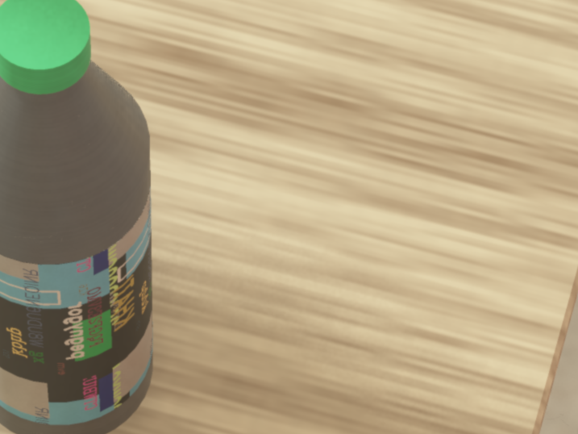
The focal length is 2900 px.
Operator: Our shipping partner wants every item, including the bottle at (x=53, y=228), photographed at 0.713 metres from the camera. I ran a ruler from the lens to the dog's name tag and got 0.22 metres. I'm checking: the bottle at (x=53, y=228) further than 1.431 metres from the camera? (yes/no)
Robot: No.
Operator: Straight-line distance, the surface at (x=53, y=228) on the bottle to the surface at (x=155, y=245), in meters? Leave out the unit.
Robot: 0.169
